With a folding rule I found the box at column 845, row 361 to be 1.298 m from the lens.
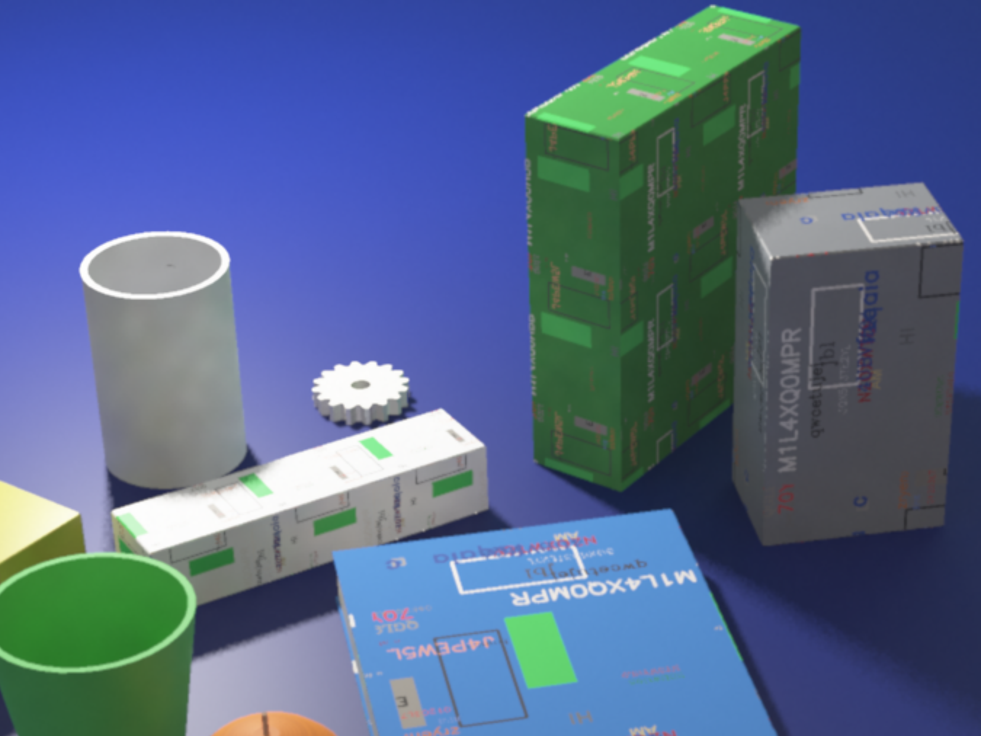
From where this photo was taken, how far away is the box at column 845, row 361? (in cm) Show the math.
Distance from the camera = 129.8 cm (from the question)
No estimate is needed, so the answer is 129.8 cm.
